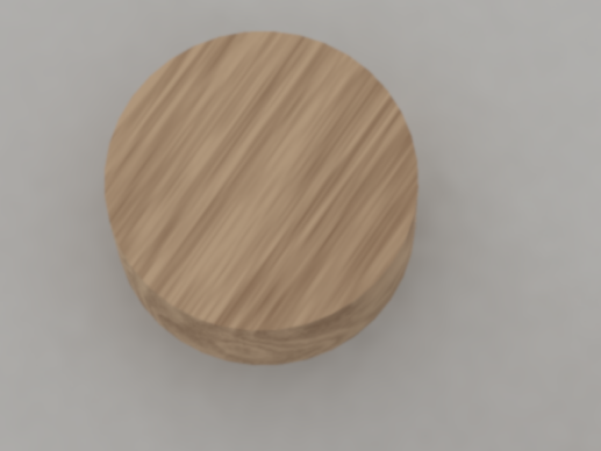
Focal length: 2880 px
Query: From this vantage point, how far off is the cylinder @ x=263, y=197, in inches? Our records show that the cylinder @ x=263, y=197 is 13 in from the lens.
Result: 13
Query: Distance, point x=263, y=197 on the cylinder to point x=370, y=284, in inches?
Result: 0.6
